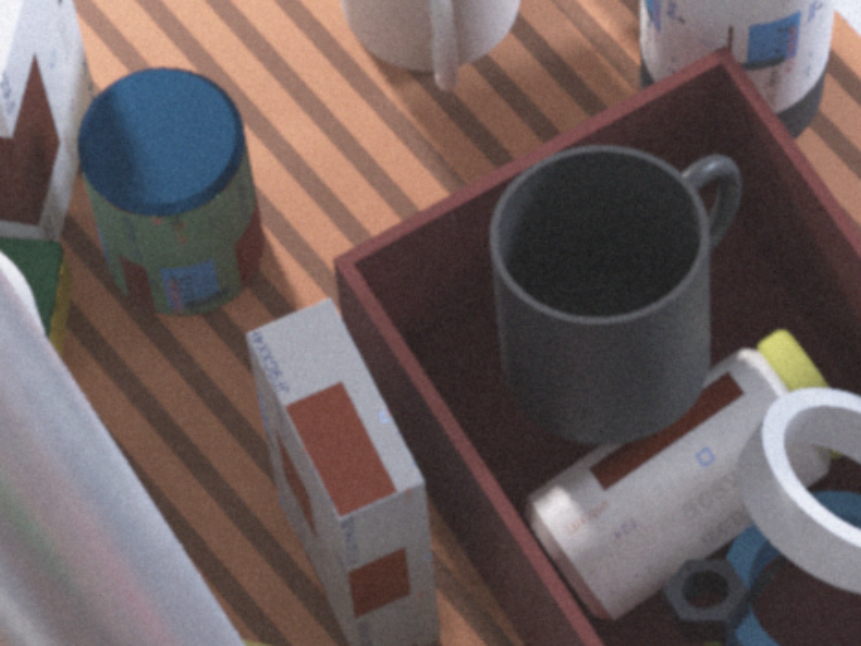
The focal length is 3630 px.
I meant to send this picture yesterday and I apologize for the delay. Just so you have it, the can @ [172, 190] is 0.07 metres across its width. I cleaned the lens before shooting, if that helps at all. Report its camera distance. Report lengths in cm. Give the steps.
Physical span ≈ 7.0 cm, as given
Endpoints: (95, 212), (251, 169)
Span in pixels = √((251 − 95)² + (212 − 169)²) = 162 px
Distance from the camera = focal length × physical span ÷ span in pixels = 3630 × 7.0 ÷ 162 = 156.9 cm
